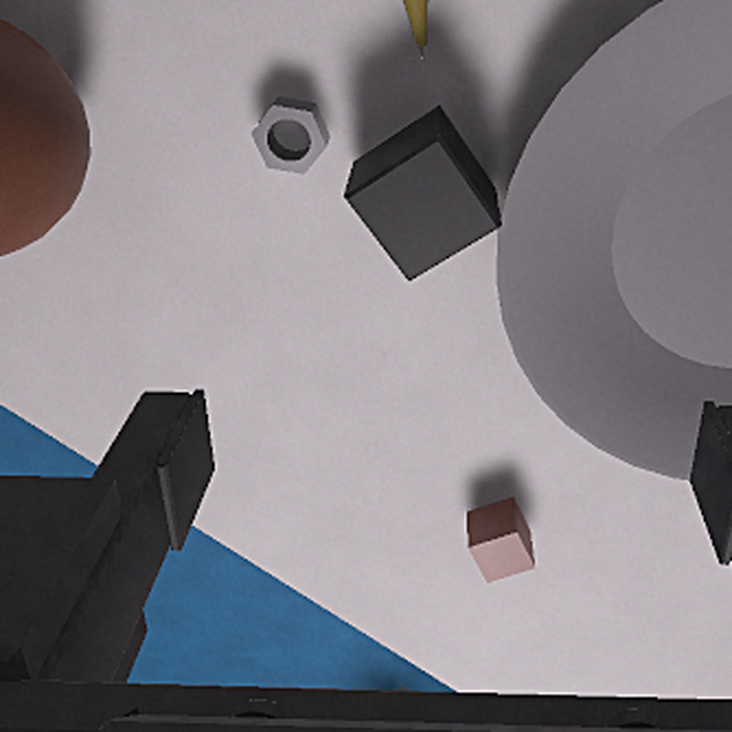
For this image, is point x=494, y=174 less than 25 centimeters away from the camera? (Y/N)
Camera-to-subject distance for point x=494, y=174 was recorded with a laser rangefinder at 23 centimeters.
Y
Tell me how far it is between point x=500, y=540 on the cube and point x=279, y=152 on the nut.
roughly 14.3 centimeters
